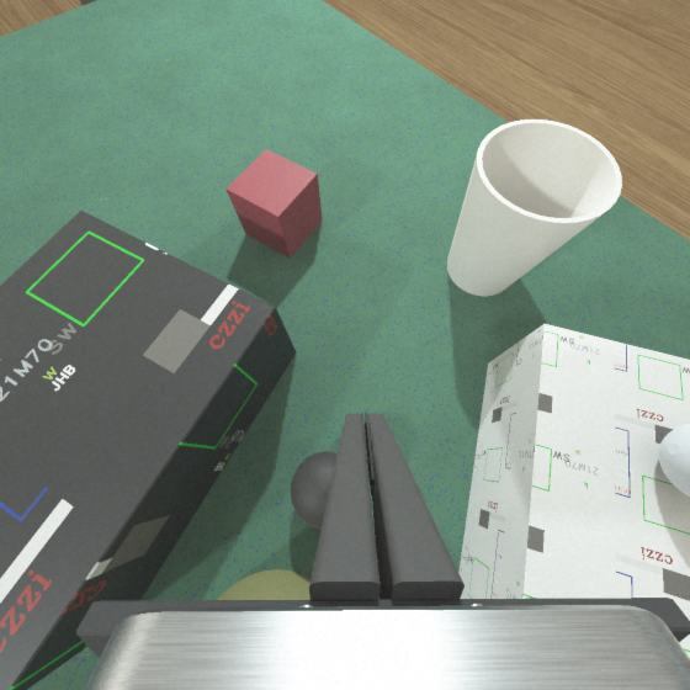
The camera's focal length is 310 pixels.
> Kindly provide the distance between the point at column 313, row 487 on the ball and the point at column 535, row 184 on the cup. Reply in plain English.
Roughly 9.8 inches.
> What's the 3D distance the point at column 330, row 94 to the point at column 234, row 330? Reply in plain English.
Somewhere around 13.2 inches.
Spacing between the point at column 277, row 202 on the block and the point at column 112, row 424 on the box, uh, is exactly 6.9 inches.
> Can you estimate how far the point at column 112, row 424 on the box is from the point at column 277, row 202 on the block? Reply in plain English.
It comes to 6.9 inches.
